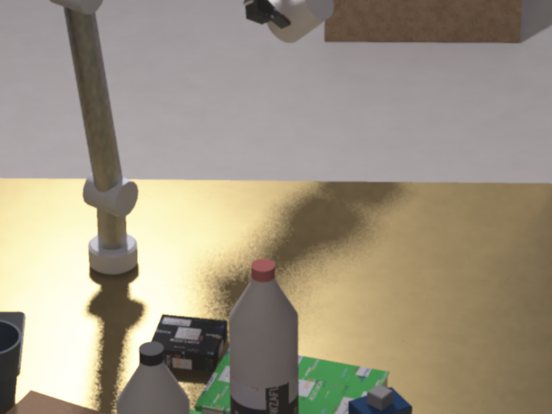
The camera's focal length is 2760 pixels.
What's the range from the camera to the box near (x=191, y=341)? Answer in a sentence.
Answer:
I'd say 3.8 m.
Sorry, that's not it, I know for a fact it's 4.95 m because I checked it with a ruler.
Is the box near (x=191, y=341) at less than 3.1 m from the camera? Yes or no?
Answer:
no
